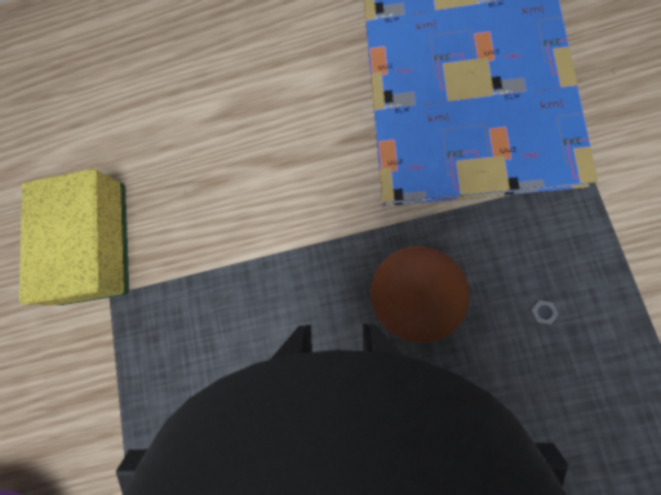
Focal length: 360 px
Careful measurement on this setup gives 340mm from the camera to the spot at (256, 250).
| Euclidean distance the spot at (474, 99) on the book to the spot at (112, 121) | 371mm |
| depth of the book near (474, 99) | 324mm |
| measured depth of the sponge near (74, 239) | 314mm |
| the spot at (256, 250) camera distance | 340mm |
